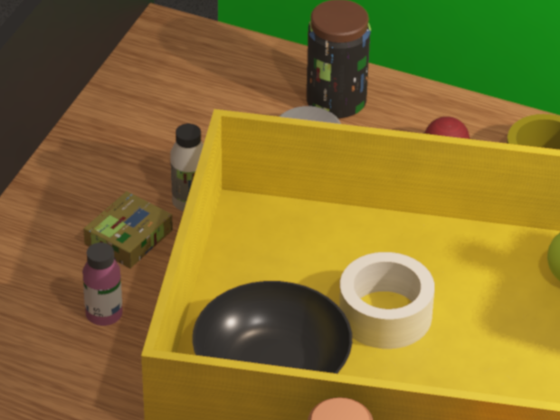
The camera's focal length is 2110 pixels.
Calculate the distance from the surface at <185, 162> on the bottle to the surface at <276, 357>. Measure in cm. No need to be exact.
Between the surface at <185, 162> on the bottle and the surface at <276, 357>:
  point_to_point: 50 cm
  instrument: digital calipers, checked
50 cm
